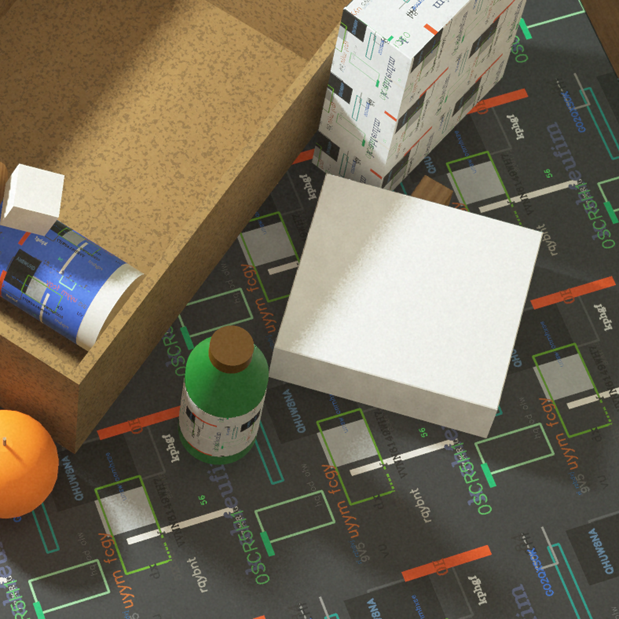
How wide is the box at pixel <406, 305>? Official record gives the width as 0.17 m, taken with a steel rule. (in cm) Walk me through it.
Actual size = 17.0 cm (given)
There's nothing to calculate: the width is 17.0 cm.
